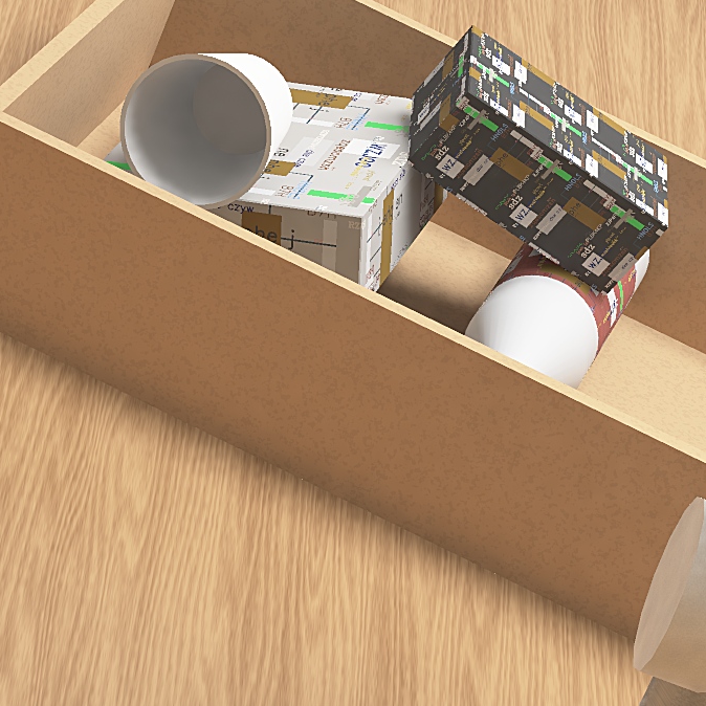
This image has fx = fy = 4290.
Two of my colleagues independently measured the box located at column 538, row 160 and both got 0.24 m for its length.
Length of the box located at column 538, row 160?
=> 0.24 m
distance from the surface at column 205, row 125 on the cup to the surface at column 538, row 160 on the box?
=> 0.28 m
